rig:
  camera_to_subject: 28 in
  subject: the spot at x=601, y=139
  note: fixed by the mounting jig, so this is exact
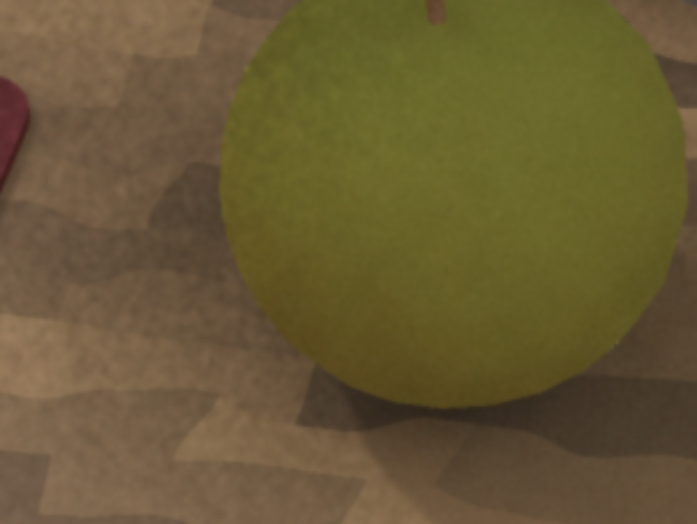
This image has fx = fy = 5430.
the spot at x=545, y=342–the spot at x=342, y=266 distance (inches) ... 1.1
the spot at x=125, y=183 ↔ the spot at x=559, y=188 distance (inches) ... 3.8
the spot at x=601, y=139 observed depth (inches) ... 28
